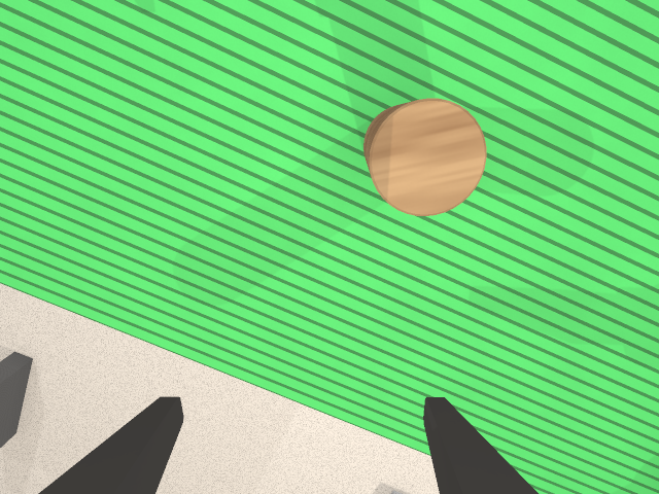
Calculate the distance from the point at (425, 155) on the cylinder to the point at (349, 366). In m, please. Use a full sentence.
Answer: A straight line from the point at (425, 155) on the cylinder to the point at (349, 366) would be 0.153m long.
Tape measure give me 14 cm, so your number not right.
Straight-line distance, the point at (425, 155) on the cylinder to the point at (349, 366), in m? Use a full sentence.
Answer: The 3D distance between the point at (425, 155) on the cylinder and the point at (349, 366) comes to 0.14m.
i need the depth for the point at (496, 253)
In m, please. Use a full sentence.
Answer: The point at (496, 253) is at a depth of 0.195m.
